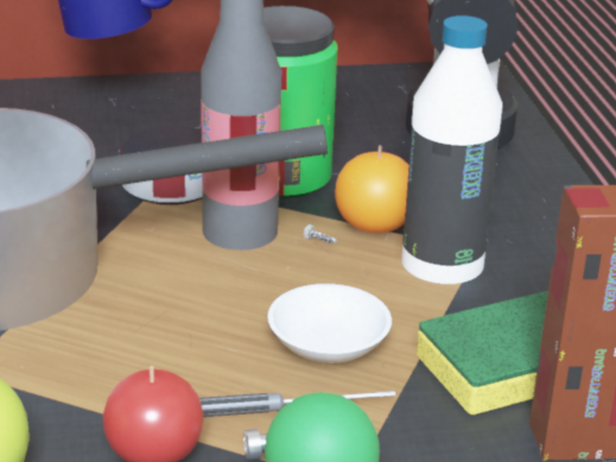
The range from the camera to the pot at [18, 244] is 89.2 cm.
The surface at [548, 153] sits 118.7 cm from the camera.
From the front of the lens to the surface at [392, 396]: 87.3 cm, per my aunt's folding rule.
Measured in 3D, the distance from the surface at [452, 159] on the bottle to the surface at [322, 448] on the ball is 28.3 cm.
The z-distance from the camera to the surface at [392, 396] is 87.3 cm.
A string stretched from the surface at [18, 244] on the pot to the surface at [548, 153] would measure 51.2 cm.
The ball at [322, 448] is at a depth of 73.9 cm.
